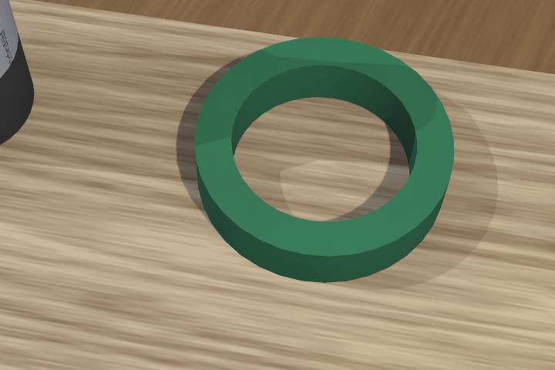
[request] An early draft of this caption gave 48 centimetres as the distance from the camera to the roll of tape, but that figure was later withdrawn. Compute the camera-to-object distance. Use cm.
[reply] Around 47.2 centimeters.
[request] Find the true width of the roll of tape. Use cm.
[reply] Around 10.4 centimeters.
